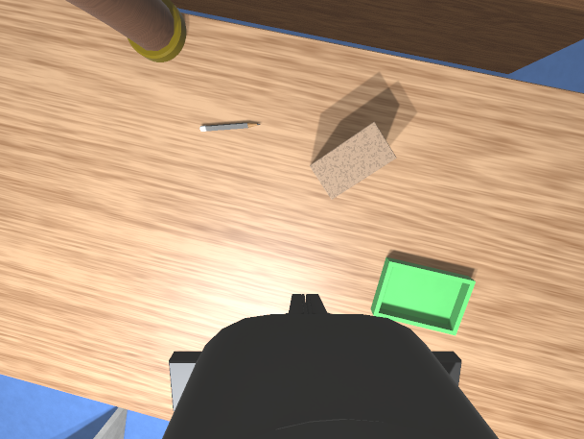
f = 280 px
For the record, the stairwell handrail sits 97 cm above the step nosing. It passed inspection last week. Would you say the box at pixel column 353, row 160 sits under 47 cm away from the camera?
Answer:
Yes
